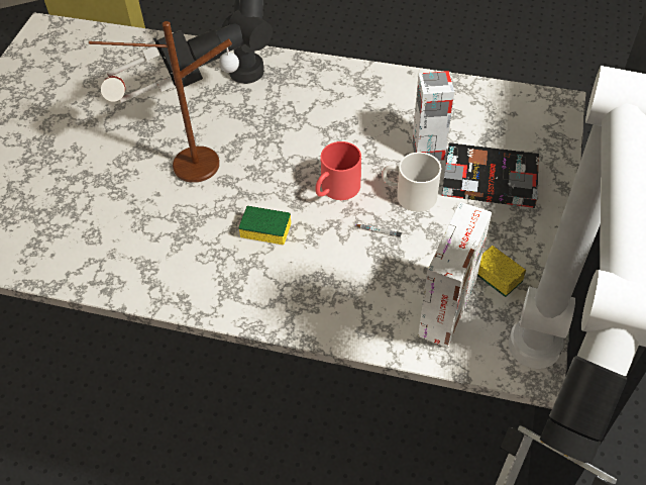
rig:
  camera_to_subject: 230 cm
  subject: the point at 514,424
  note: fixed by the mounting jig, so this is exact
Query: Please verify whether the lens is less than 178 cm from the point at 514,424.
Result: No
